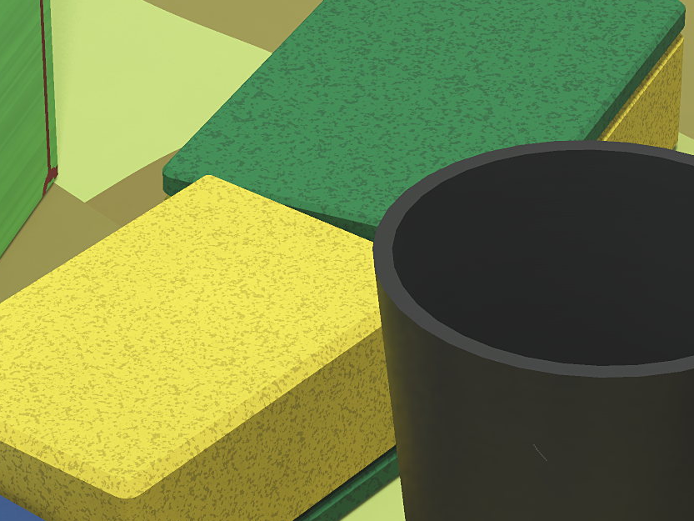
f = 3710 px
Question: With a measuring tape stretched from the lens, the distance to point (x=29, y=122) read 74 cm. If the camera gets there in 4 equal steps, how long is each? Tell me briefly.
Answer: Going by the figure you gave, it's 18.5 cm.

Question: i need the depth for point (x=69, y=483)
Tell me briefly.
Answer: Point (x=69, y=483) is at a depth of 61.3 cm.

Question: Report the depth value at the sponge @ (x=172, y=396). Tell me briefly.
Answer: The camera sees the sponge @ (x=172, y=396) at a depth of 62.8 cm.

